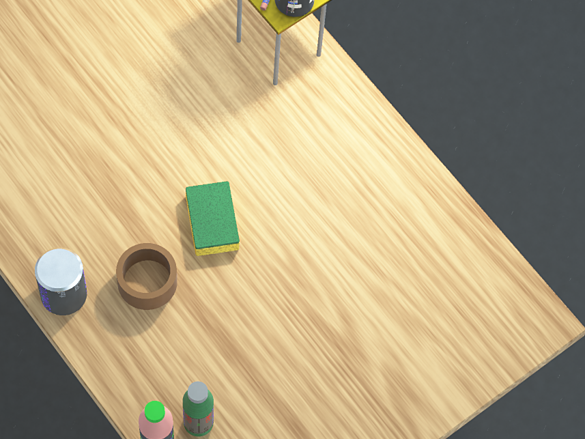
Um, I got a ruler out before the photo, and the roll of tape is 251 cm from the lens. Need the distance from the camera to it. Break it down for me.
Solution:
Depth = 251.0 cm (from the question)
So the depth is 251.0 cm.
